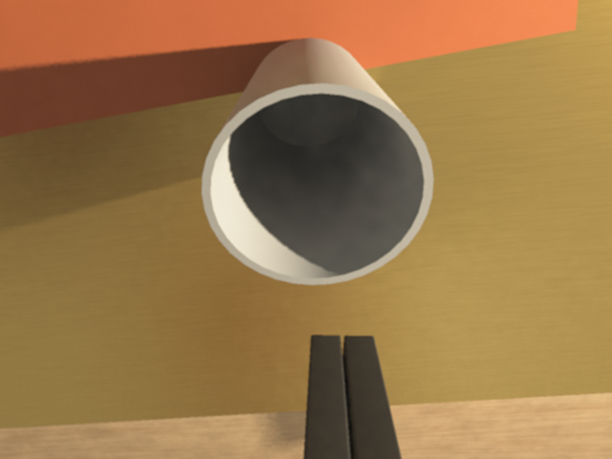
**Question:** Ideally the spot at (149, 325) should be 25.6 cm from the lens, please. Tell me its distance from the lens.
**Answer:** Close to 34.4 cm.

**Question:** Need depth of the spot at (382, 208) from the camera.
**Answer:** Around 21.7 cm.

